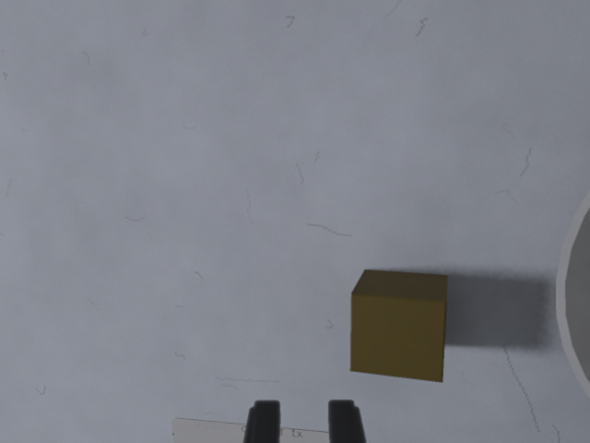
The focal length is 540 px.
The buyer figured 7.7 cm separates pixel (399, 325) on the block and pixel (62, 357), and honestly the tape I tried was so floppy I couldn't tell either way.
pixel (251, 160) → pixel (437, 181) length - 8.2 cm
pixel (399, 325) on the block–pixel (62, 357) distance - 19.4 cm
